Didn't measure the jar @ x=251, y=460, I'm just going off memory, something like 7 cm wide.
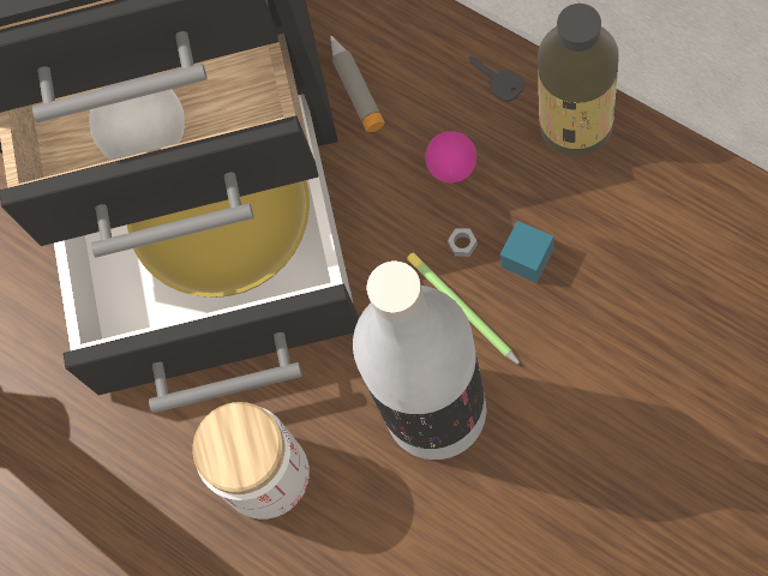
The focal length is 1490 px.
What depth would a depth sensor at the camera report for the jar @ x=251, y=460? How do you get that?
Physical size ≈ 6.7 cm
Endpoints: (221, 497), (281, 422)
Apparent size = √((281 − 221)² + (497 − 422)²) = 96 px
Distance from the camera = focal length × physical size ÷ apparent size = 1490 × 6.7 ÷ 96 = 104.0 cm
